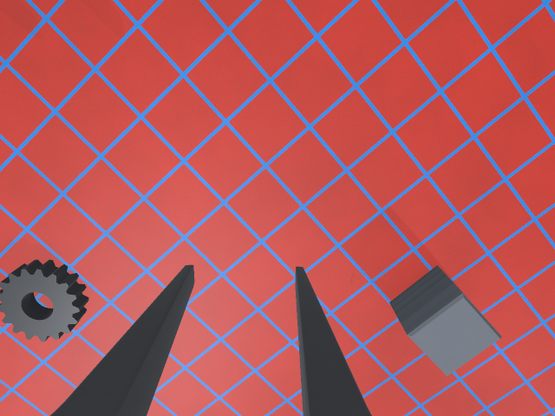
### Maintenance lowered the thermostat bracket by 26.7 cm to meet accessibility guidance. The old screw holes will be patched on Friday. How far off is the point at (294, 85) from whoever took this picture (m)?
~0.176 m

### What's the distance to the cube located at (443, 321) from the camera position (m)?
~0.176 m

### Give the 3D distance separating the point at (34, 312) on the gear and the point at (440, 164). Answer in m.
~0.208 m

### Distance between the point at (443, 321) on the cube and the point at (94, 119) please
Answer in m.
~0.177 m

